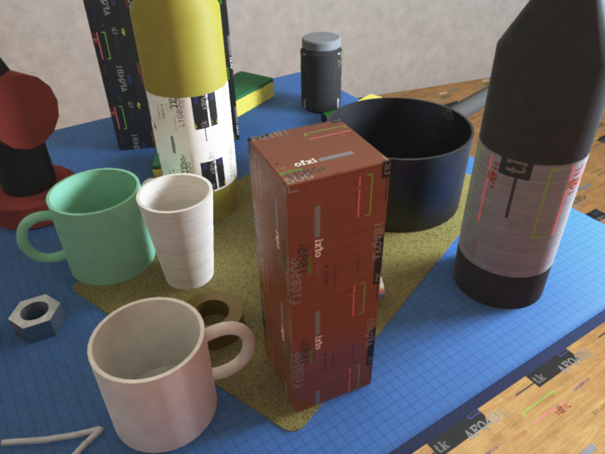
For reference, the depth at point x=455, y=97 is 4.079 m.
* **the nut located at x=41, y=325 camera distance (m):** 0.579
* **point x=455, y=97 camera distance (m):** 4.079
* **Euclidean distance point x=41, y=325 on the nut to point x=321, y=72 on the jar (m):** 0.686
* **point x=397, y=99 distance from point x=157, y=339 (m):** 0.533
